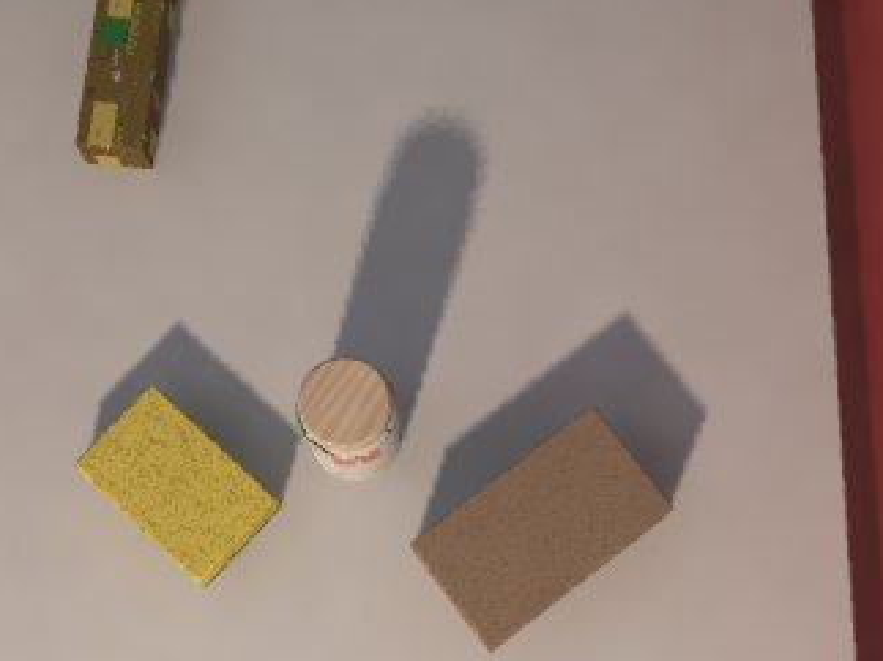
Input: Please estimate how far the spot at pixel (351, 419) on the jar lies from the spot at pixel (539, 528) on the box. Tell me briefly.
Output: ~5.7 inches
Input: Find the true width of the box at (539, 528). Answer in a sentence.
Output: I'd estimate 3.2 inches.
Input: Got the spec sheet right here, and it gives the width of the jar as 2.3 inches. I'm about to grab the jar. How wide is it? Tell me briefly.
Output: 2.3 inches wide.
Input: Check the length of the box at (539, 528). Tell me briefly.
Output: 5.8 inches.
